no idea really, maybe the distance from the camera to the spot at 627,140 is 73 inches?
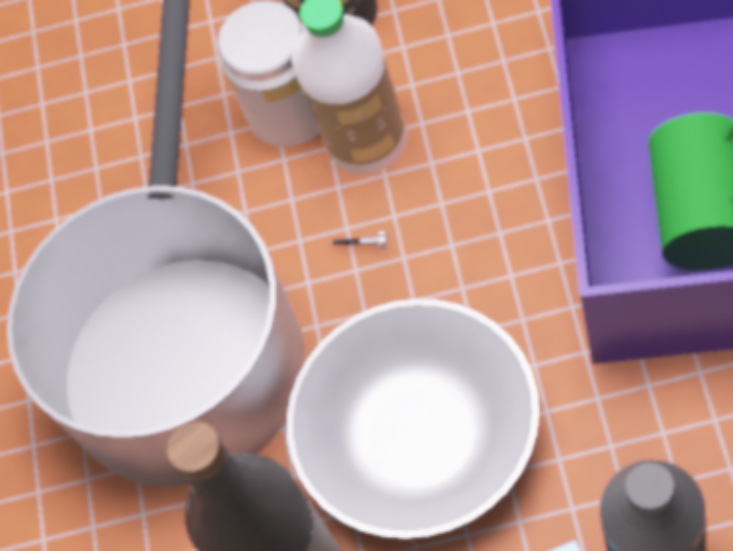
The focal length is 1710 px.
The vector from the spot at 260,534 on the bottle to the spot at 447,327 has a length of 11.5 inches.
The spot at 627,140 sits 53.5 inches from the camera.
